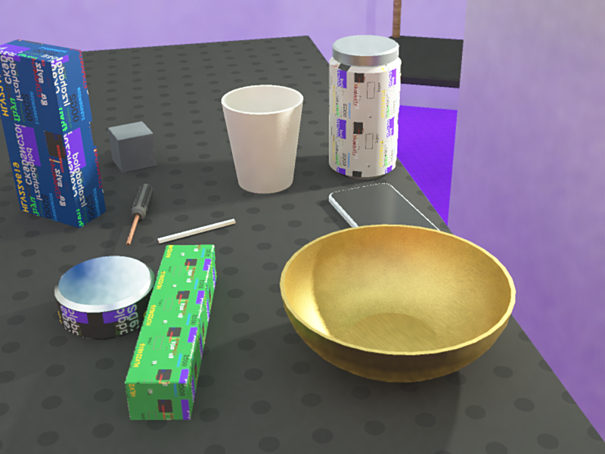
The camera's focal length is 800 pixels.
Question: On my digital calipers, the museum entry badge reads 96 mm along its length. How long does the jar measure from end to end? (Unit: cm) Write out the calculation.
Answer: Distance: about 91.2 cm
Edge pixels: (364, 35), (364, 178)
Size in the image = 178 - 35 = 143 px
Real size = distance * size in the image / focal length = 91.2 * 143 / 800 = 16.3 cm
